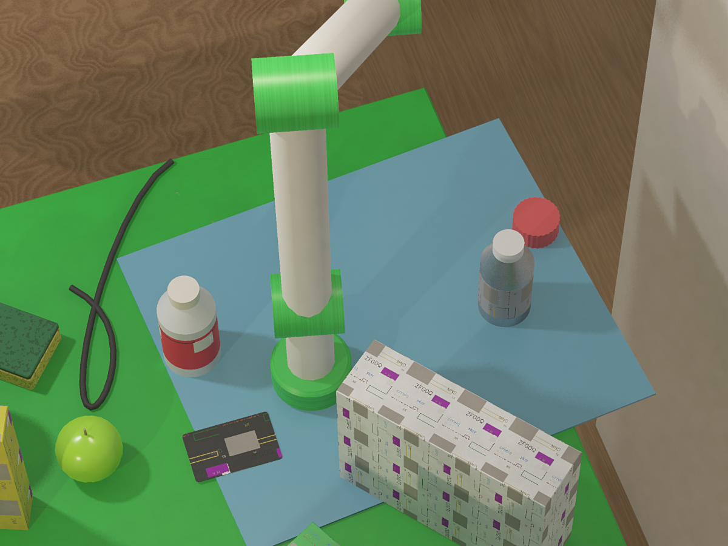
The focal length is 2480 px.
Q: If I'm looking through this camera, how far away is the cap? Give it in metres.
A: 2.48 metres
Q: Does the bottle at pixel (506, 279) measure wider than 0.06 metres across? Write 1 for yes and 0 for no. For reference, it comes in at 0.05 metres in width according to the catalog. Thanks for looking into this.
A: 0
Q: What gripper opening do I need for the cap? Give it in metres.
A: 0.04 metres
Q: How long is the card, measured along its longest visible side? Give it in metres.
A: 0.08 metres
